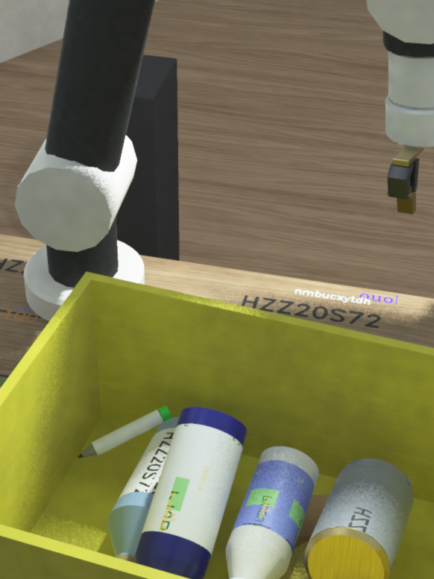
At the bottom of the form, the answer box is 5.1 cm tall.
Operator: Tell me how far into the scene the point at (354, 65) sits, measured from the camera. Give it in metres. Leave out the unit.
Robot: 3.697
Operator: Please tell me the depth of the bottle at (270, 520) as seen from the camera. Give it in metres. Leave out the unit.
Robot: 0.918
